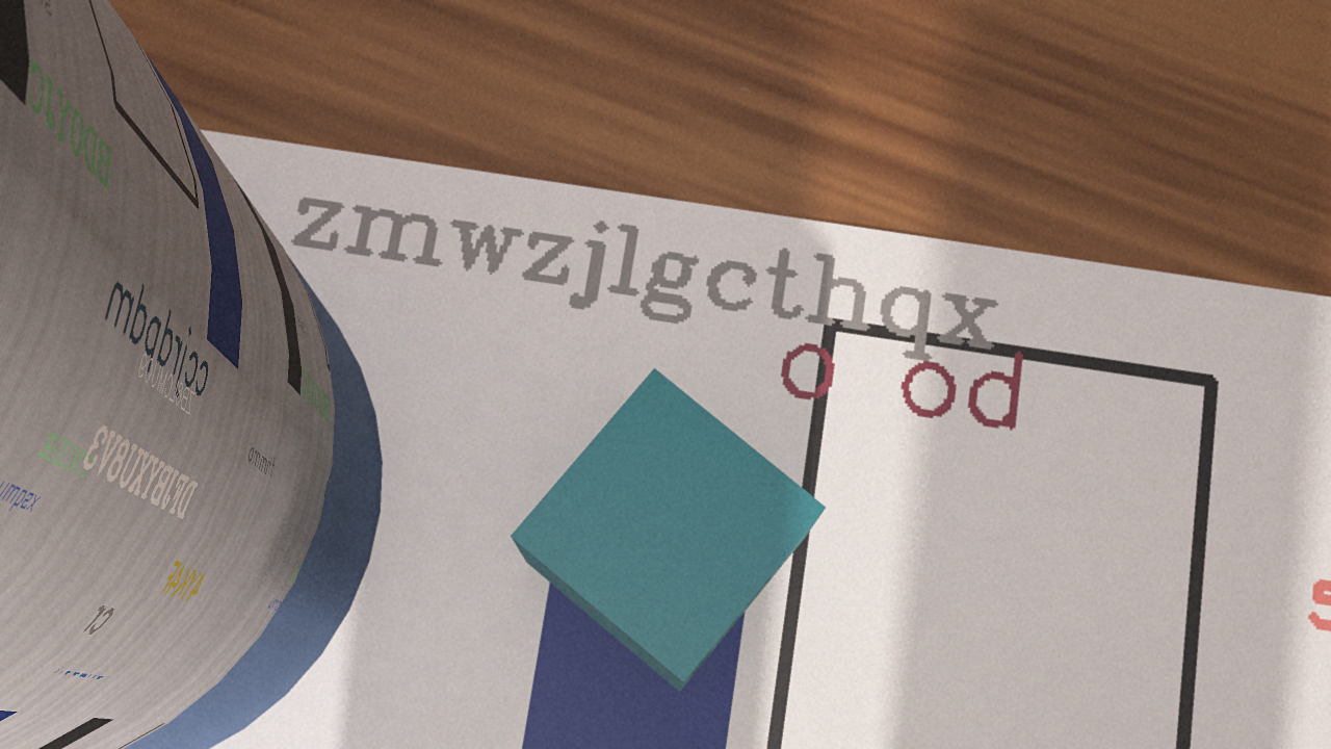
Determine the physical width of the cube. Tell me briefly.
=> Approximately 1.2 in.
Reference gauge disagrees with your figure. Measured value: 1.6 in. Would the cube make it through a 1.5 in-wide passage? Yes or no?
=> No
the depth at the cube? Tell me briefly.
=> That's 11.7 in.
